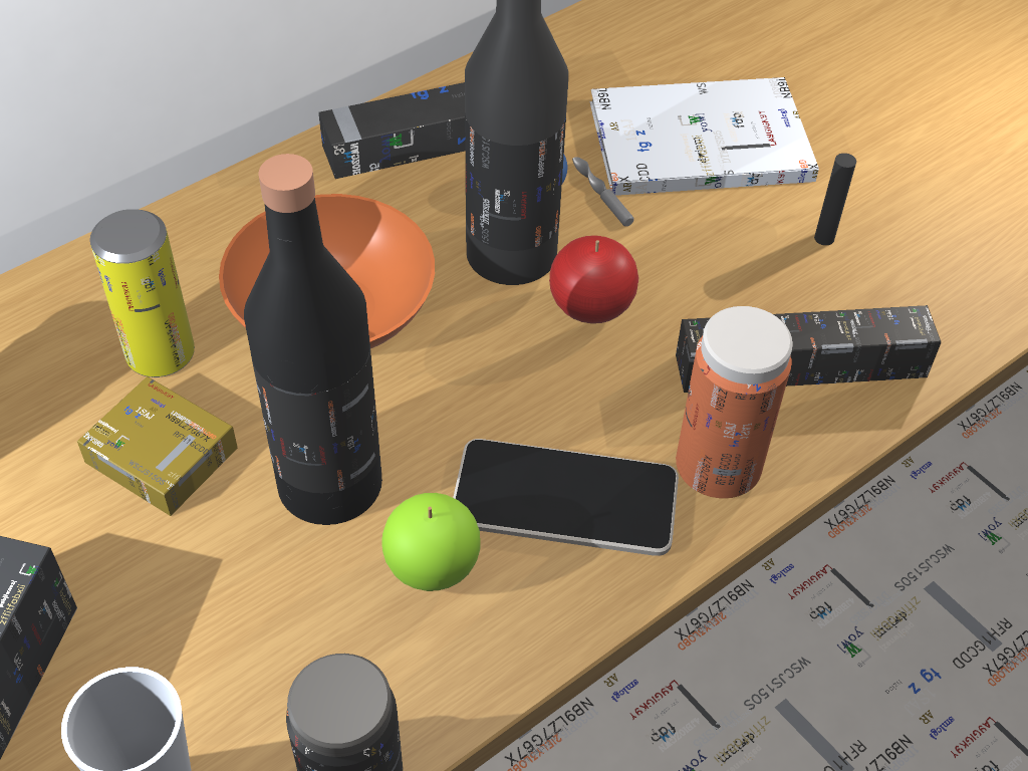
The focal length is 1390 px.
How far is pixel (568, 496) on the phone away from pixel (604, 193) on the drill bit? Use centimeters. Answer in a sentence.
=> As the crow flies, pixel (568, 496) on the phone to pixel (604, 193) on the drill bit is 31.5 centimetres.
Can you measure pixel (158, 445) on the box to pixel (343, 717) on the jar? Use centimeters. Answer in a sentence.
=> Measured in 3D, the distance from pixel (158, 445) on the box to pixel (343, 717) on the jar is 30.5 centimetres.
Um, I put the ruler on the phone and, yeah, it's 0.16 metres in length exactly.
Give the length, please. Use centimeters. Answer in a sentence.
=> The overall length of the phone works out to 16 centimetres.
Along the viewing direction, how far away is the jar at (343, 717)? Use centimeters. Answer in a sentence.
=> The jar at (343, 717) is at a depth of 79.2 centimetres.
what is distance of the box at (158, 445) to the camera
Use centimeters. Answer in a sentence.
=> In camera coordinates, the box at (158, 445) has a depth of 101.4 centimetres.
